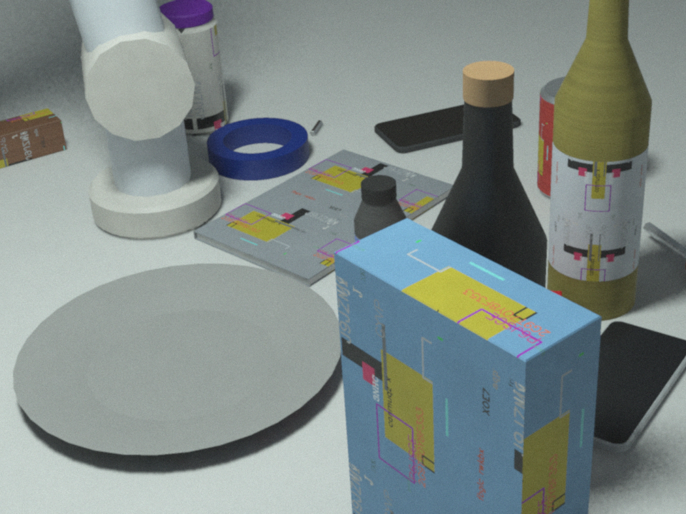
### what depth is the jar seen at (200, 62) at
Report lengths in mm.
1300 millimetres

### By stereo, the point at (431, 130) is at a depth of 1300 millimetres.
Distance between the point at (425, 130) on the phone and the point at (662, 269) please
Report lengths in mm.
364 millimetres

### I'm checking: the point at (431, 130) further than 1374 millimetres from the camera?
no

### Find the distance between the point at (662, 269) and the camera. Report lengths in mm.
1035 millimetres

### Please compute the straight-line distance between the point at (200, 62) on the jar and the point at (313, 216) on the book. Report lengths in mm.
268 millimetres

